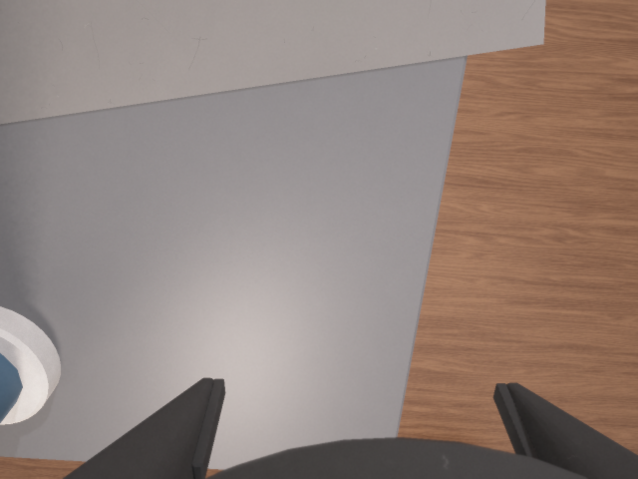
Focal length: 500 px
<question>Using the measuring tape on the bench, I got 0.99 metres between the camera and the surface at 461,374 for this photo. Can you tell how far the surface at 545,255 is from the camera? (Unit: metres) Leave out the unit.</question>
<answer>0.875</answer>
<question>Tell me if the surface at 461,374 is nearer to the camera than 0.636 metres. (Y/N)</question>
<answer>N.</answer>
